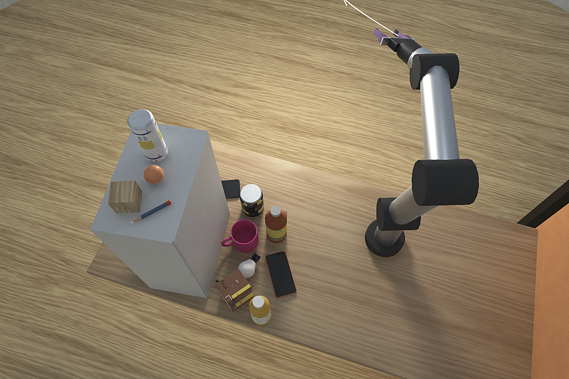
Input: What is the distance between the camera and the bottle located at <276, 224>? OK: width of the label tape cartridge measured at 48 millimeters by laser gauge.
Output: Roughly 1273 millimeters.
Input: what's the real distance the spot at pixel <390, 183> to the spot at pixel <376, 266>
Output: Around 1104 millimeters, point to point.
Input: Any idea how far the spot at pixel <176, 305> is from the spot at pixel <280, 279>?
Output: roughly 942 millimeters
